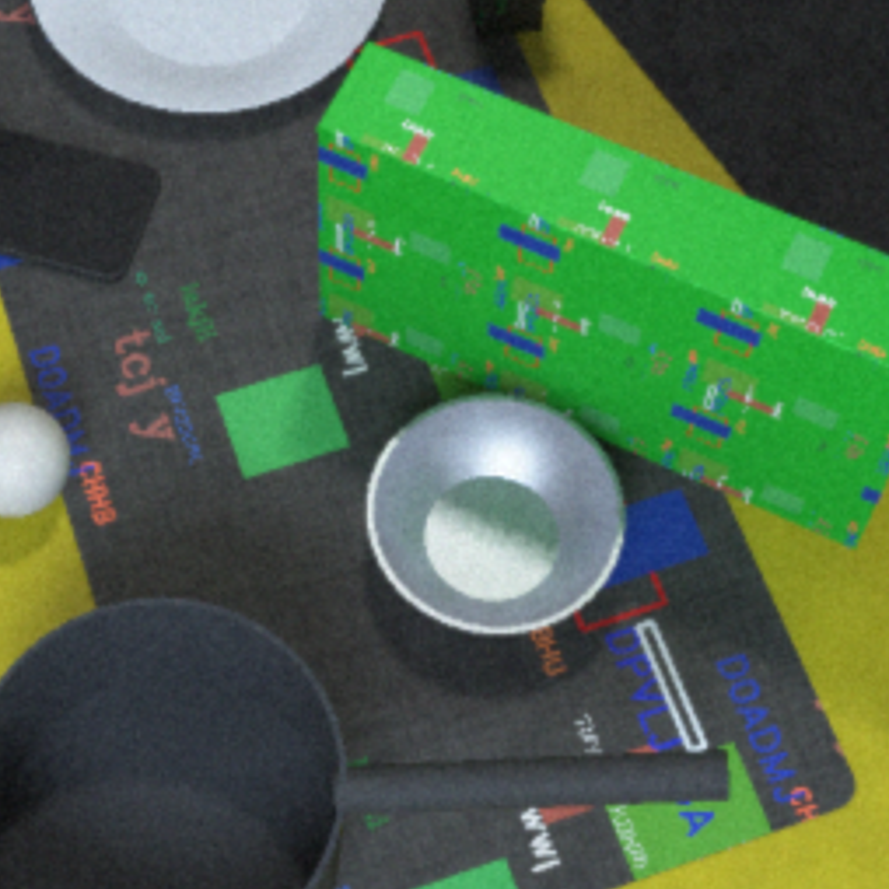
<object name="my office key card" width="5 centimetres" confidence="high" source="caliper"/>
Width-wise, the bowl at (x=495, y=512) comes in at 13 centimetres.
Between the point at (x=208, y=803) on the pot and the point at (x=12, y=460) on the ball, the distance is 19 centimetres.
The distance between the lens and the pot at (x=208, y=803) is 116 centimetres.
